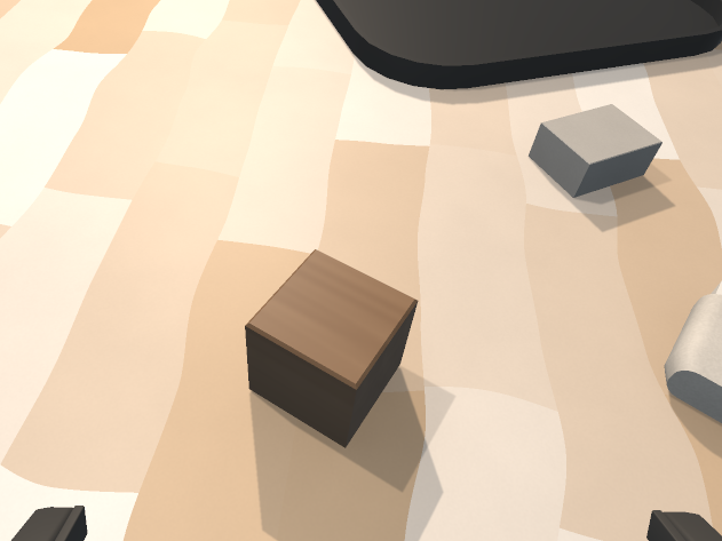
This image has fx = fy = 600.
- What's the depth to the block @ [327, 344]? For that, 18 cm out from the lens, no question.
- 18 cm
